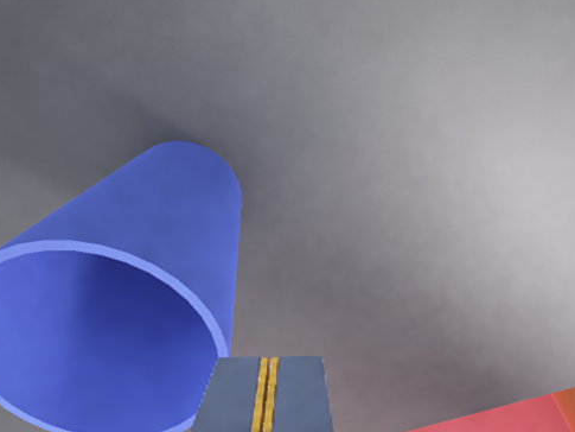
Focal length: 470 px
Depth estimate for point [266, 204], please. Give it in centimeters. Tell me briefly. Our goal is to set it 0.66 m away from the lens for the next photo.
24.3 centimeters from the camera.
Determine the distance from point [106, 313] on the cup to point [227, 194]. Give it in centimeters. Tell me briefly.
Around 7 centimeters.
